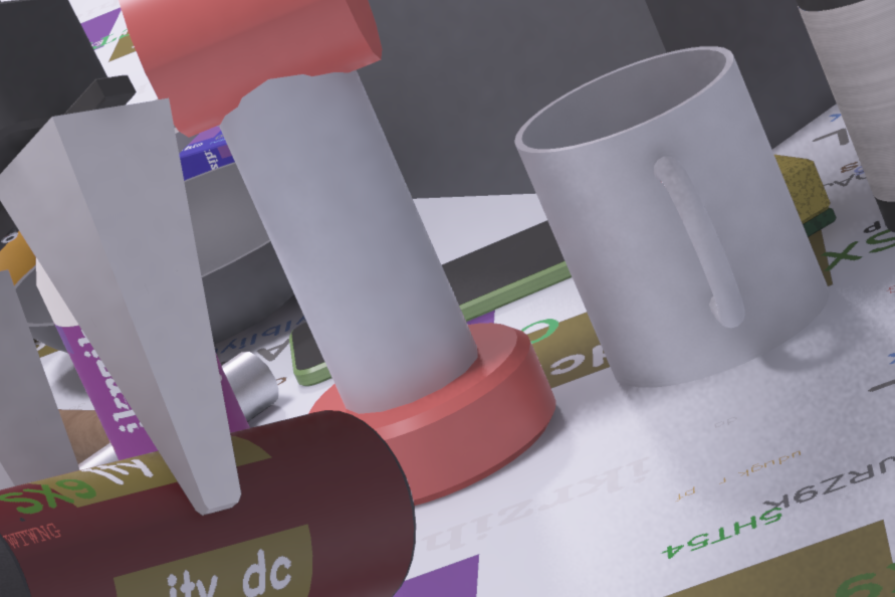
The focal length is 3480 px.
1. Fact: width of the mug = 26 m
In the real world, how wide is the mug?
It looks closer to 0.09 m, so I'd double-check that 26 m.
